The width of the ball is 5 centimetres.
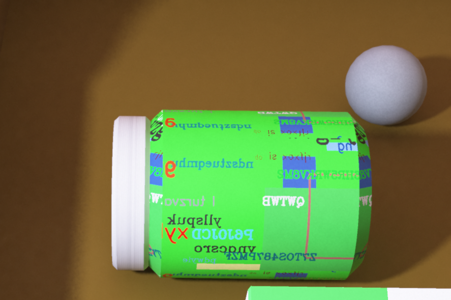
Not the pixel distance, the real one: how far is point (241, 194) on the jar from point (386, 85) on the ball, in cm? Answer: 18.1 centimetres.
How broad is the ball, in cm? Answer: 5 centimetres.
